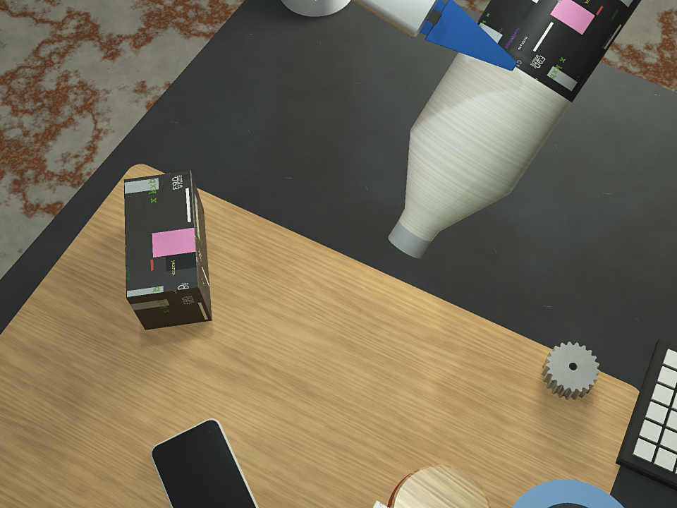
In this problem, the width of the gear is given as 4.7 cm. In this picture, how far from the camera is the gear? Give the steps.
True size ≈ 4.7 cm (your figure)
Endpoints: (547, 355), (592, 385)
Apparent size = √((592 − 547)² + (385 − 355)²) = 54 px
Focal length ≈ 820 px
Distance from the camera = focal length × true size ÷ apparent size = 820 × 4.7 ÷ 54 = 71.4 cm
